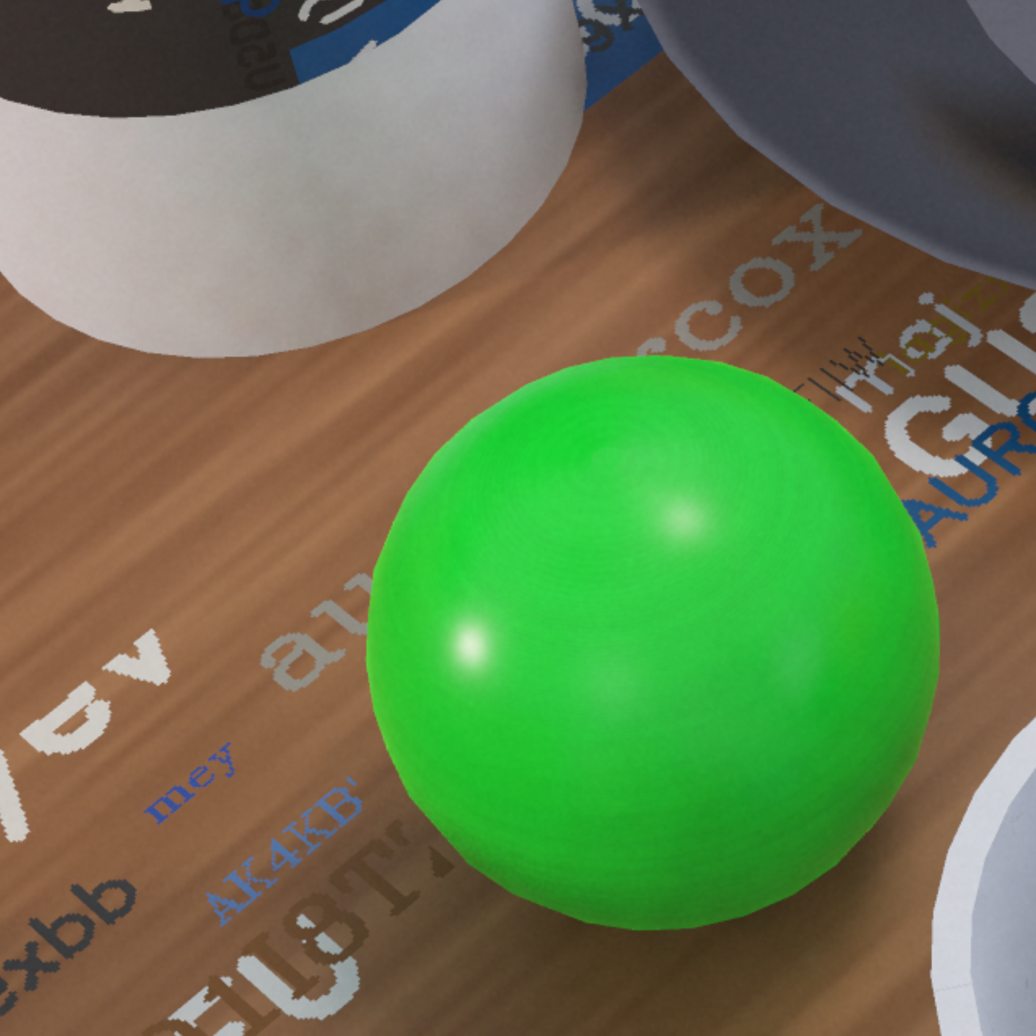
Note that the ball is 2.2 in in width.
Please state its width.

You said it's 2.2 in.

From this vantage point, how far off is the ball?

The depth is 17 in.

